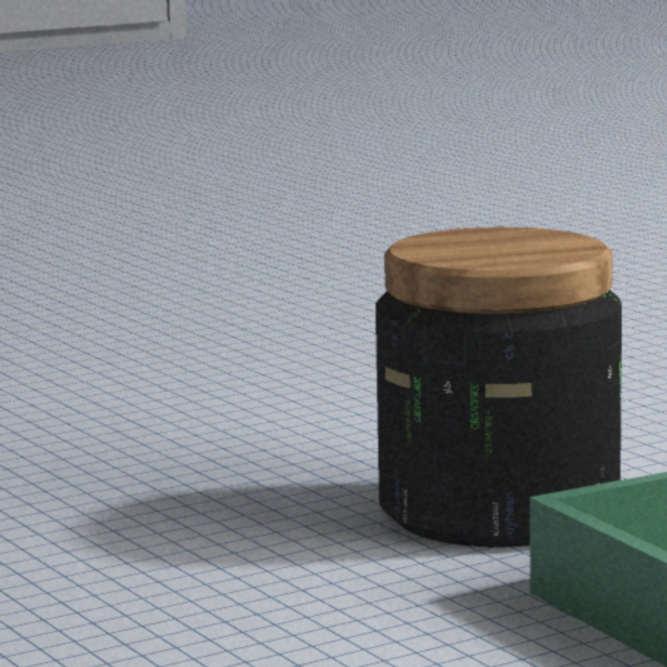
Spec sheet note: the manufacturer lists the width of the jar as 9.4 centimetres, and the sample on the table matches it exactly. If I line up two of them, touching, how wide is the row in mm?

That comes to 188 millimeters.

